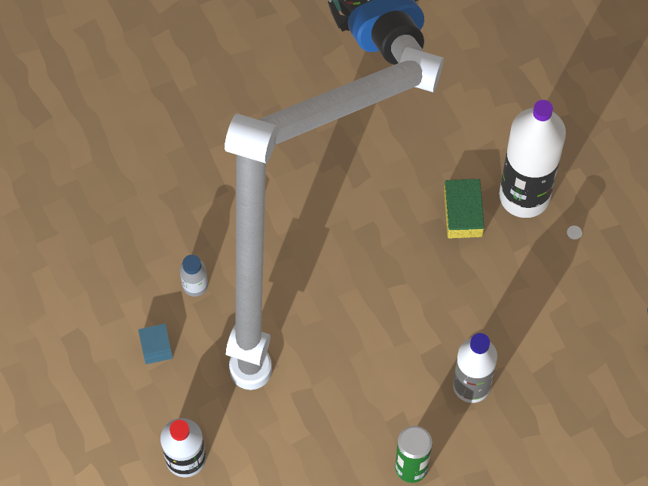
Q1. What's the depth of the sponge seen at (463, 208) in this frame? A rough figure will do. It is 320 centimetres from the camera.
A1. 320 centimetres

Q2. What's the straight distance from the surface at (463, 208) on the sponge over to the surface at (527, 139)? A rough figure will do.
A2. Approximately 23 centimetres

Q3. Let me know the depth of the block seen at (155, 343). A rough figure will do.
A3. Approximately 309 centimetres

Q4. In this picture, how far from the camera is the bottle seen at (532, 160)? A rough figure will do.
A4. Approximately 304 centimetres

